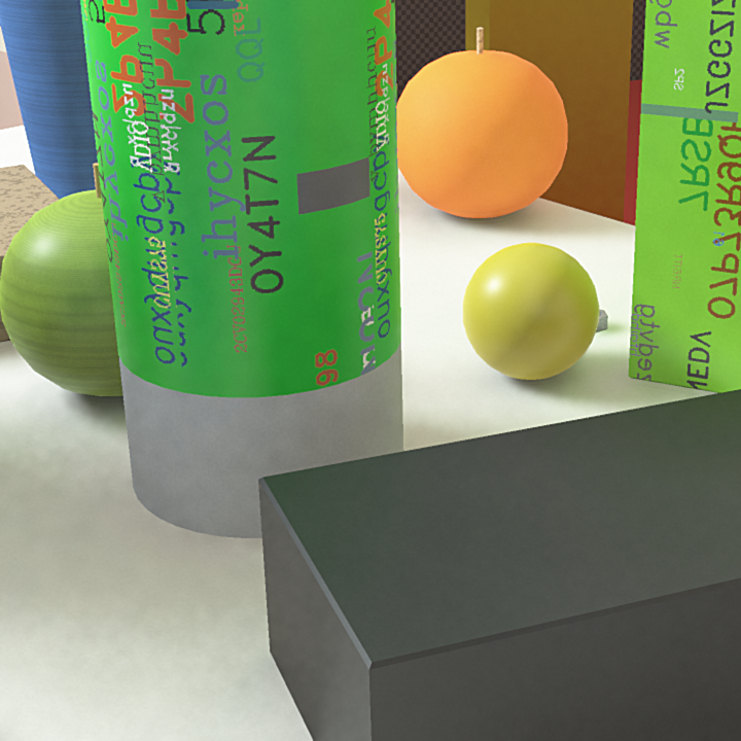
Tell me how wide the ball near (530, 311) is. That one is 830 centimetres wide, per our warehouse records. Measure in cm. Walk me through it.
830 centimetres can't be right, so I'll go by the picture.
Distance ≈ 44.9 cm
Endpoints: (482, 263), (578, 358)
Span in pixels = √((578 - 482)² + (358 - 263)²) = 135 px
Focal length ≈ 1470 px
Physical span = distance × span in pixels / focal length = 44.9 × 135 / 1470 = 4.1 cm
